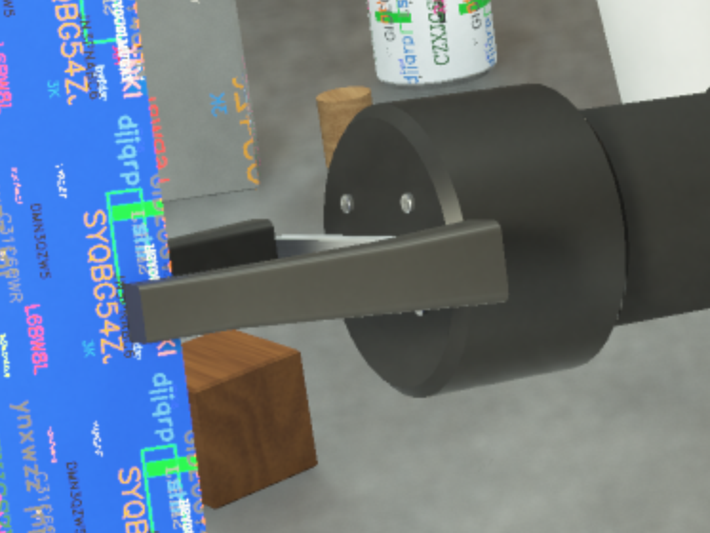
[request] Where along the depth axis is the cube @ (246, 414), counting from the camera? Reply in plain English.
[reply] Depth: 29.7 inches.
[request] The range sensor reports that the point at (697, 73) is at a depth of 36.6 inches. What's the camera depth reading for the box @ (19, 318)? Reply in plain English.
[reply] That's 19.4 inches.
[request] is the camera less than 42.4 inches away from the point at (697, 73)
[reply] yes
